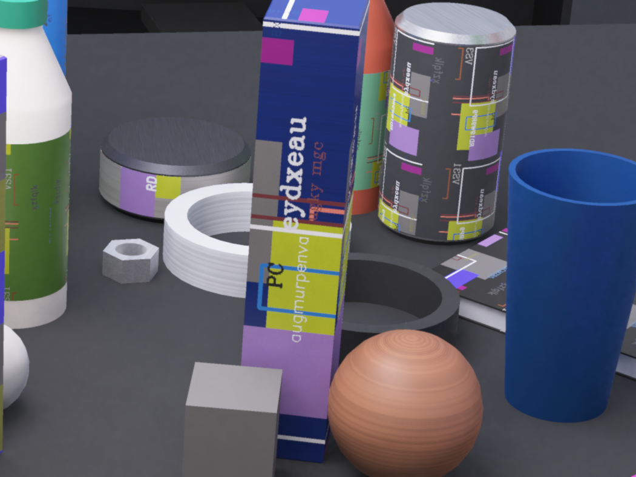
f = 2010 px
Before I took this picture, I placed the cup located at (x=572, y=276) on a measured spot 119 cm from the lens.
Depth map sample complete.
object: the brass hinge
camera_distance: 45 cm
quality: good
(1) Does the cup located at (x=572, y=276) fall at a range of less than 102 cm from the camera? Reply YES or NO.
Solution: NO
